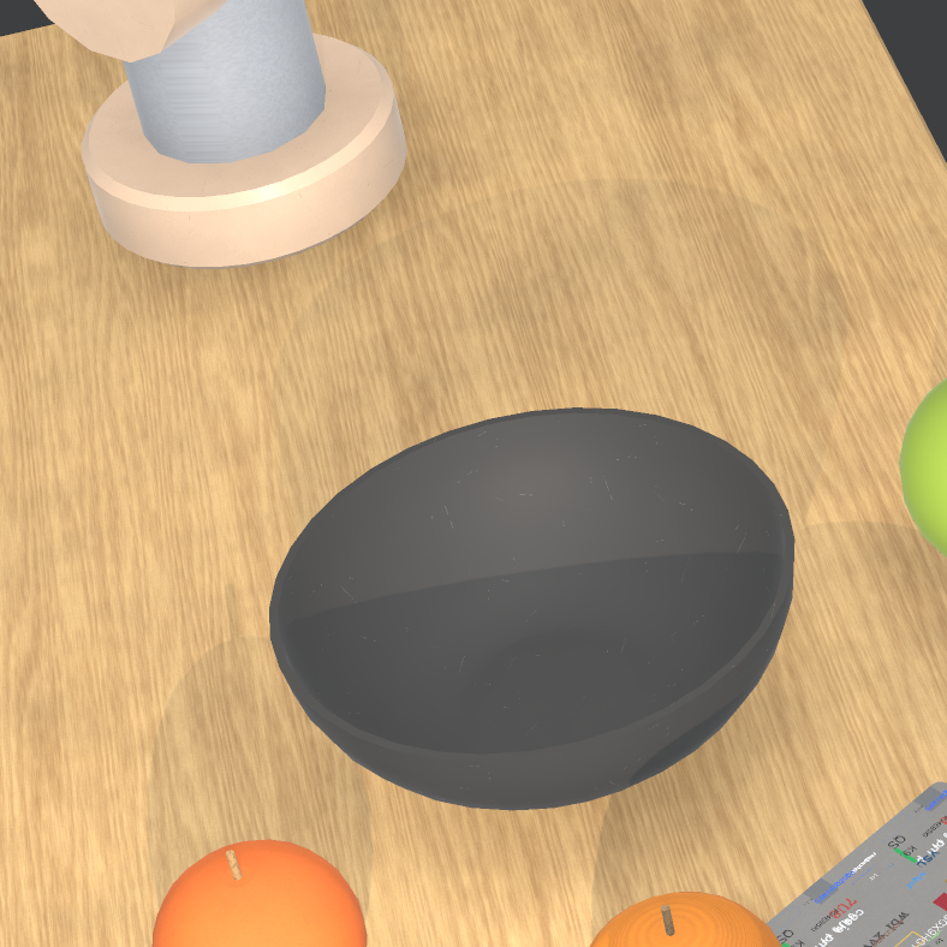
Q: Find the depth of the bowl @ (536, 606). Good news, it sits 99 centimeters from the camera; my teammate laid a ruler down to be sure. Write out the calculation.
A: Distance = 99.0 cm (given)
There's nothing to calculate: the depth is 99.0 cm.
